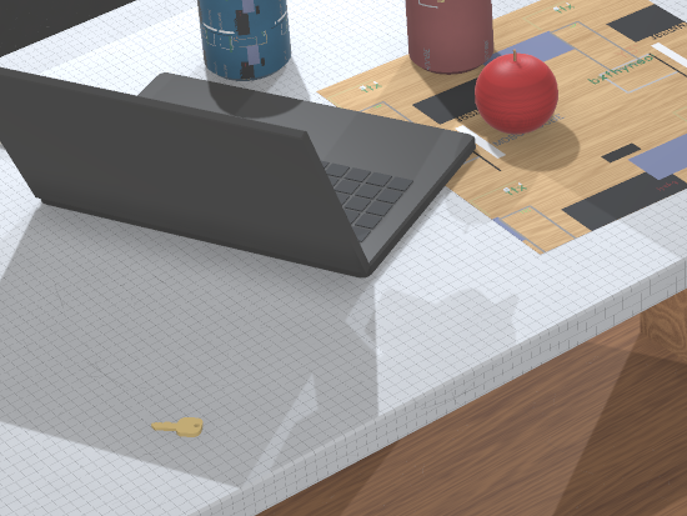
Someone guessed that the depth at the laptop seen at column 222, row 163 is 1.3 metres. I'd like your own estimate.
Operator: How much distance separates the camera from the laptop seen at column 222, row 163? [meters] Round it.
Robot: 2.1
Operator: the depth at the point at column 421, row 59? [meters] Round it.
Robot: 2.4
